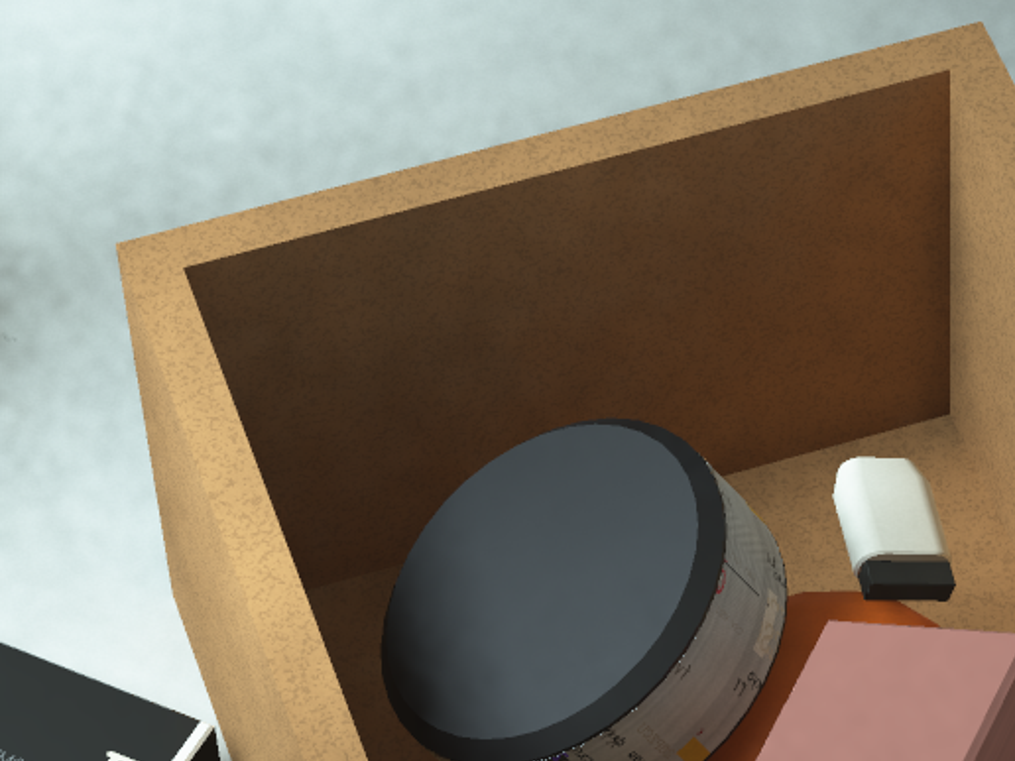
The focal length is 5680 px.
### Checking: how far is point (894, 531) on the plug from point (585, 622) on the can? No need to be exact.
8 cm.

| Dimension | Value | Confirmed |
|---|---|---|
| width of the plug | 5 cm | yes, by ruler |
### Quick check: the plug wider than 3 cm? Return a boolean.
True

